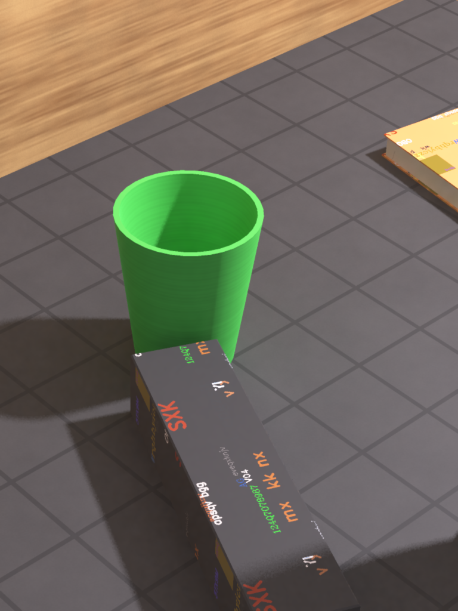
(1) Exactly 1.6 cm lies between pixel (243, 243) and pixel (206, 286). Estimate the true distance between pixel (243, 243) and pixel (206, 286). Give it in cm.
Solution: 1.6 cm
